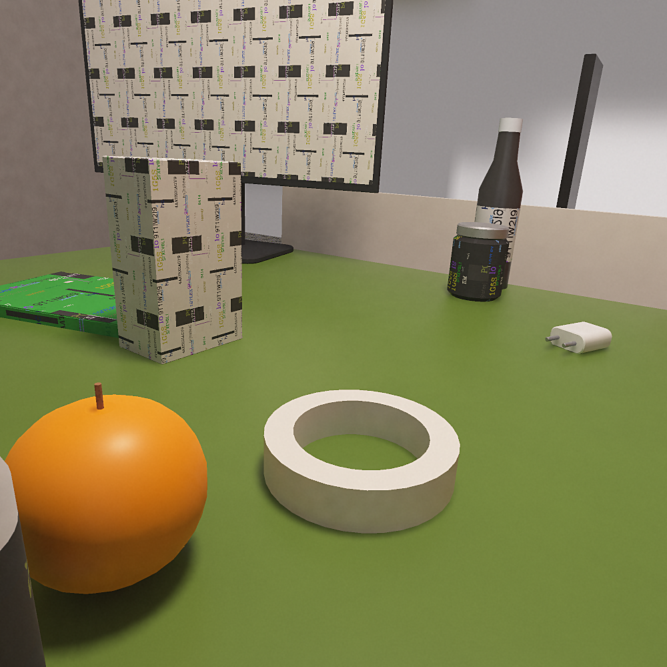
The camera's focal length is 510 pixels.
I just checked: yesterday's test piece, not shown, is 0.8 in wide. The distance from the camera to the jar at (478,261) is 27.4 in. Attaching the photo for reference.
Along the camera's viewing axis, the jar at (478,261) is 27.4 in out.
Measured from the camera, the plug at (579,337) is 20.7 in away.
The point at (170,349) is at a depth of 17.9 in.
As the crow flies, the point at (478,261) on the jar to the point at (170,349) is 17.1 in.
